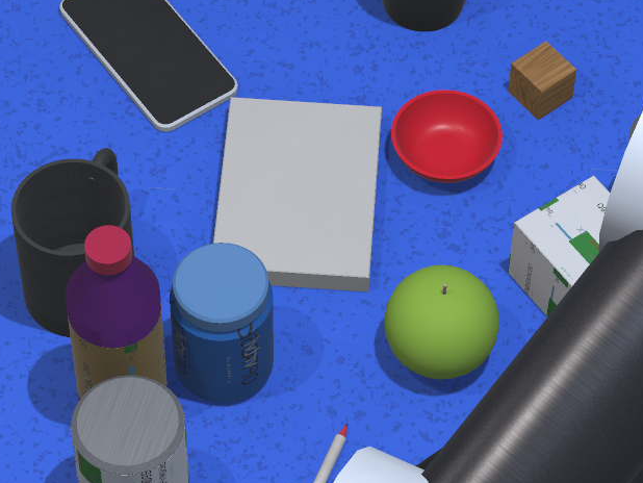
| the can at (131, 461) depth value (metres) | 1.6 |
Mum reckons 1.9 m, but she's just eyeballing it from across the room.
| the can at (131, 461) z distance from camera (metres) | 1.6 |
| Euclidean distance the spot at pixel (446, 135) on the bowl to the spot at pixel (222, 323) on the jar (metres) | 0.3 |
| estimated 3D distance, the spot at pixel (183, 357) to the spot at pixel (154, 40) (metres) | 0.3 |
